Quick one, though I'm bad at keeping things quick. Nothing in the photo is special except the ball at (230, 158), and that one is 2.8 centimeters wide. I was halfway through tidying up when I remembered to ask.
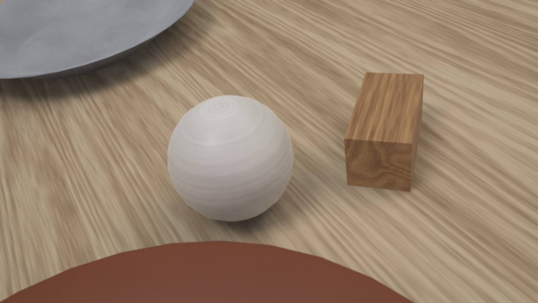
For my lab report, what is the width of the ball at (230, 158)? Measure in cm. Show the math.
Real size = 2.8 cm (from the question)
There's nothing to calculate: the width is 2.8 cm.
